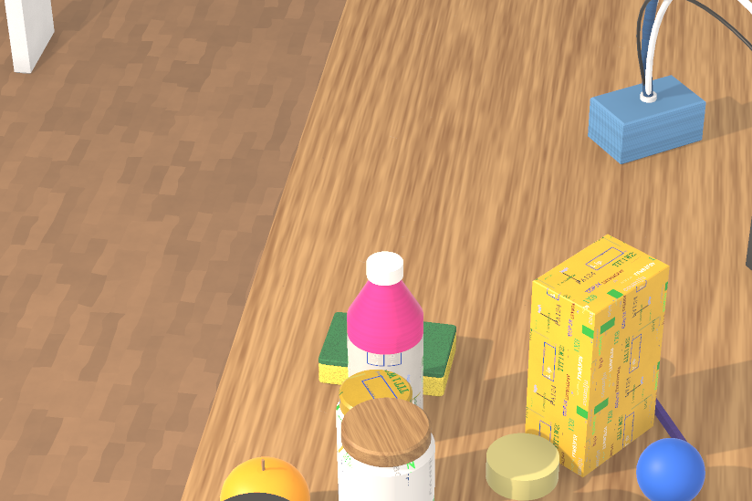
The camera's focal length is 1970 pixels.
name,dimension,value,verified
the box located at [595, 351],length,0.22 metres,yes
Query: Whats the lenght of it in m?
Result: 0.22 metres.
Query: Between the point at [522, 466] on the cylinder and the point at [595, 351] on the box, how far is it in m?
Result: 0.14 metres.
